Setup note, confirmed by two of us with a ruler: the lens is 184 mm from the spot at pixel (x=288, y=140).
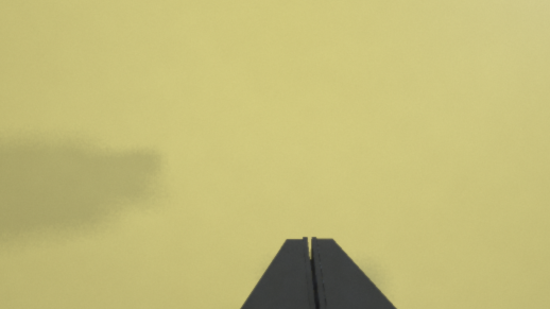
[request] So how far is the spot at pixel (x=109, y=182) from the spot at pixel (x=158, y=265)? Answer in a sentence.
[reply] As the crow flies, the spot at pixel (x=109, y=182) to the spot at pixel (x=158, y=265) is 52 mm.
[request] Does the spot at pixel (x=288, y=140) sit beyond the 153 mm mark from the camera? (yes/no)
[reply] yes
